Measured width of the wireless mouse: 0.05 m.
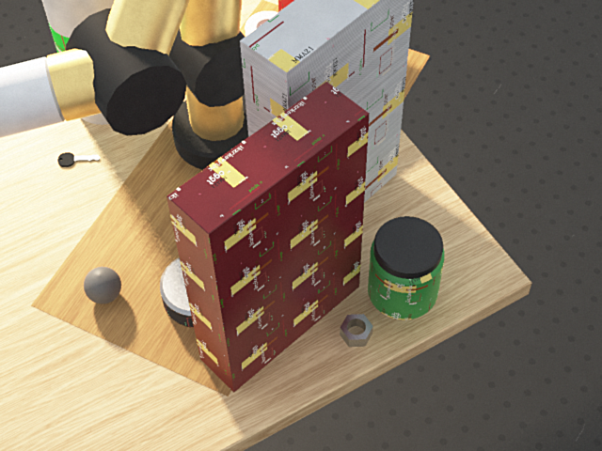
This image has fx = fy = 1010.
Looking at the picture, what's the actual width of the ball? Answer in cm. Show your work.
Distance ≈ 113.9 cm
Edges: (84, 285), (120, 285)
Size in pixels = 120 - 84 = 36 px
True size = distance * size in pixels / focal length = 113.9 * 36 / 1010 = 4.1 cm
